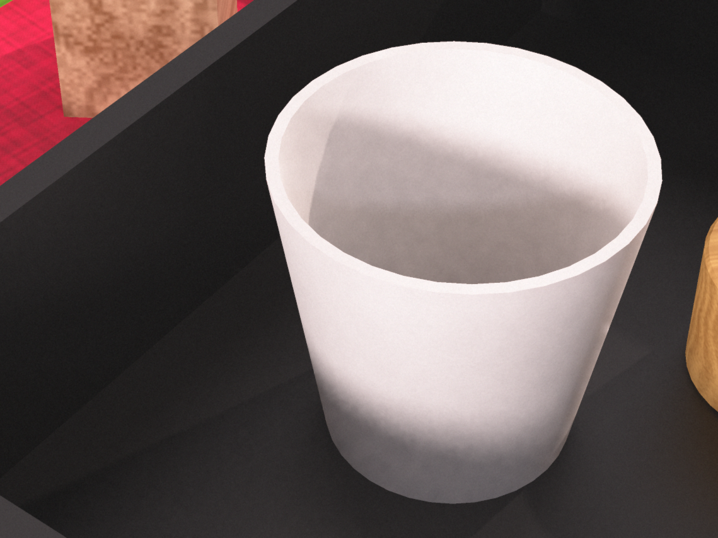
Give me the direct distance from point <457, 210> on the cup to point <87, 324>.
94 millimeters

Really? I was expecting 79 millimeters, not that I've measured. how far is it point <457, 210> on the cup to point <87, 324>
94 millimeters

